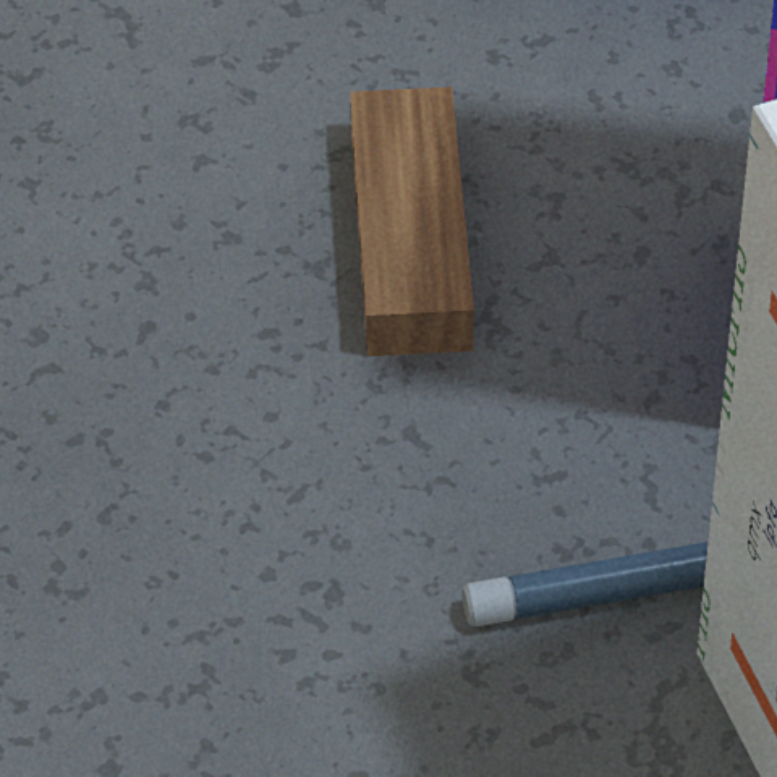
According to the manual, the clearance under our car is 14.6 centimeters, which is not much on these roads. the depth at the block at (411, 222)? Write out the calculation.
Actual span: about 2.6 cm
Edges: (357, 224), (464, 217)
Span in the image = sqrt((464 - 357)^2 + (224 - 217)^2) = 107 px
Focal length: about 3410 px
Depth = focal length * actual span / span in the image = 3410 * 2.6 / 107 = 82.9 cm
